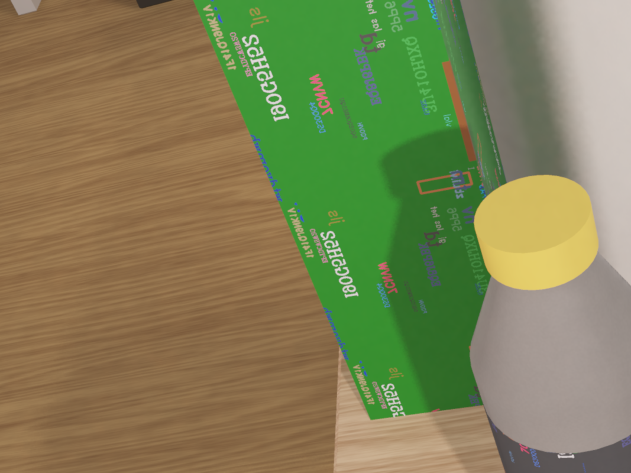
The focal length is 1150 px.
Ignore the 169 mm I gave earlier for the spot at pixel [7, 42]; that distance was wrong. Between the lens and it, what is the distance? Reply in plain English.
The distance from the camera to the spot at pixel [7, 42] is 2553 mm.
